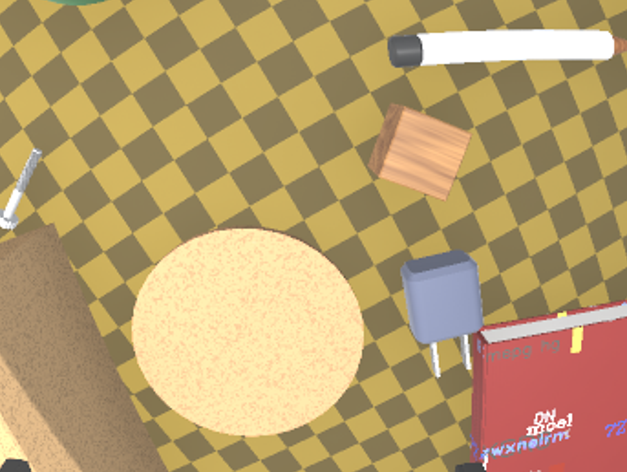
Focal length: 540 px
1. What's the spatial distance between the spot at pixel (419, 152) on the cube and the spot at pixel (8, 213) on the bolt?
~14.8 cm.
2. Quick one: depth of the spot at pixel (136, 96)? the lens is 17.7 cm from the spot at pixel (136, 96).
17.7 cm.
